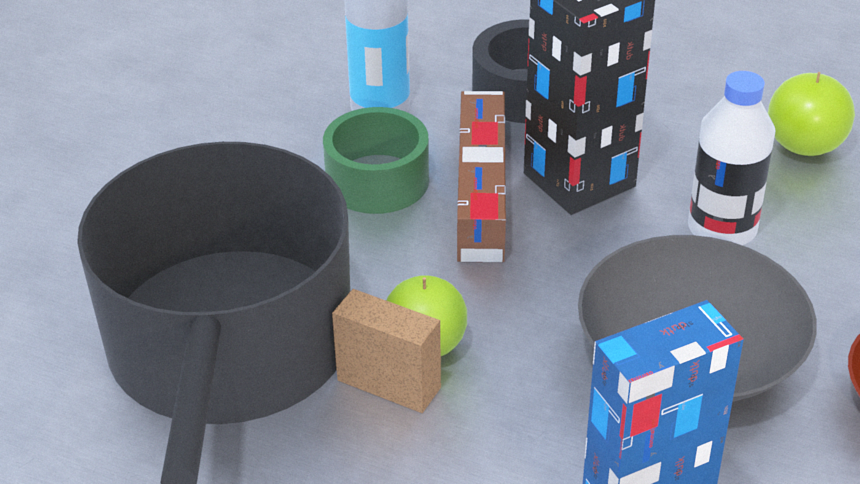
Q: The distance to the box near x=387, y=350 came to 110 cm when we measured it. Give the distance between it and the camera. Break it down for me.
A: Distance from the camera ≈ 110.0 cm (your figure)
There's nothing to calculate: the depth is 110.0 cm.
